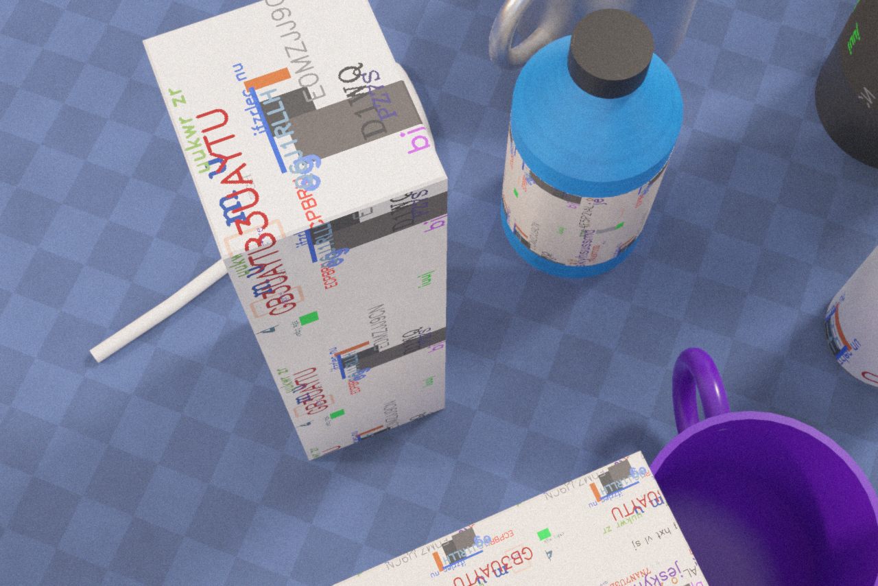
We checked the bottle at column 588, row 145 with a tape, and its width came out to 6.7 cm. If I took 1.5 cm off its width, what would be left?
5.2 cm
